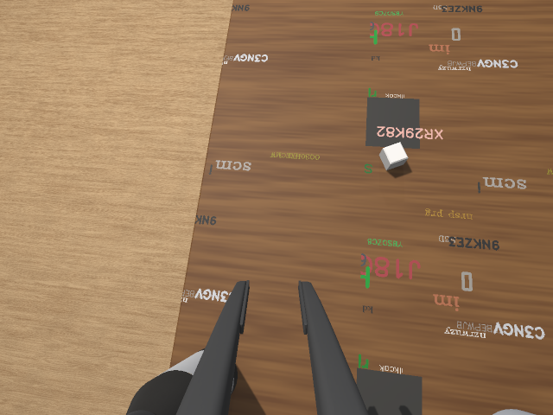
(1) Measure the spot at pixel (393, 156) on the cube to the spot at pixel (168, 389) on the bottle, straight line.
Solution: The spot at pixel (393, 156) on the cube and the spot at pixel (168, 389) on the bottle are 0.26 m apart.
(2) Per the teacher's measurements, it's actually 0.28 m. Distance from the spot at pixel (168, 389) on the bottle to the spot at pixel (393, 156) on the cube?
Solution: The segment joining the spot at pixel (393, 156) on the cube and the spot at pixel (168, 389) on the bottle has a length of 0.28 m.
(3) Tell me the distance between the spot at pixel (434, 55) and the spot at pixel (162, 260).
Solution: A string stretched from the spot at pixel (434, 55) to the spot at pixel (162, 260) would measure 1.17 m.
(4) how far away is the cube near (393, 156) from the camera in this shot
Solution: Seen from the camera, the cube near (393, 156) lies at a depth of 0.31 m.
